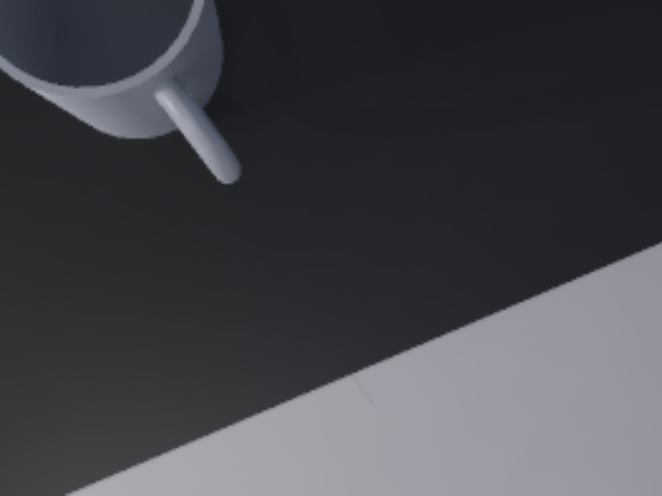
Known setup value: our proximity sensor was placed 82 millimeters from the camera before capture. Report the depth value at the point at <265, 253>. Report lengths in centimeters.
It's roughly 32cm from the lens.

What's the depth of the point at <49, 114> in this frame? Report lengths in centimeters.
Close to 30.9cm.

